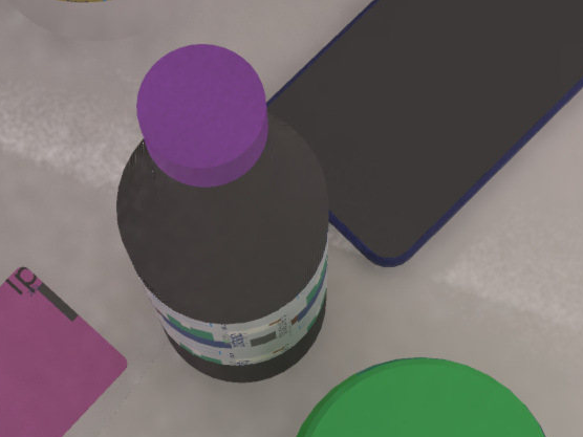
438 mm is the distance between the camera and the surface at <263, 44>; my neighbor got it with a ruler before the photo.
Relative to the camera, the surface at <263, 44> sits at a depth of 438 mm.
